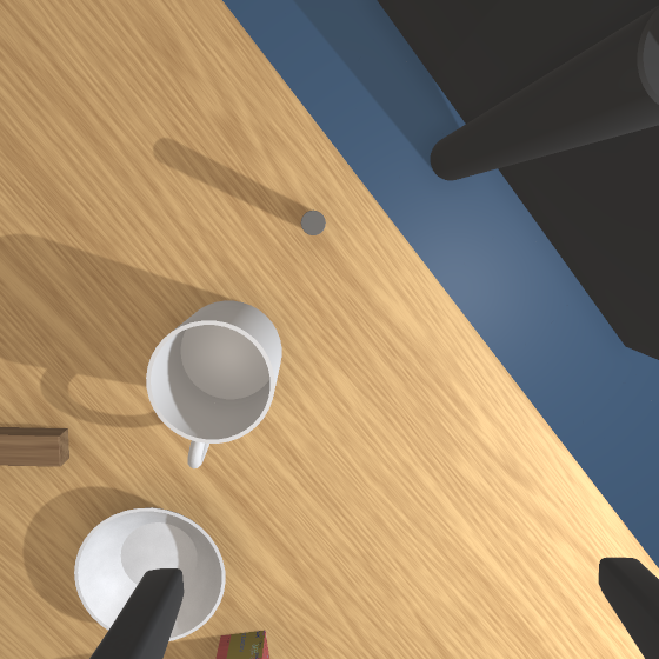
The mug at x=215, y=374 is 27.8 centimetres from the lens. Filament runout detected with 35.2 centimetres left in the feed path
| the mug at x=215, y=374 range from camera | 27.8 centimetres |
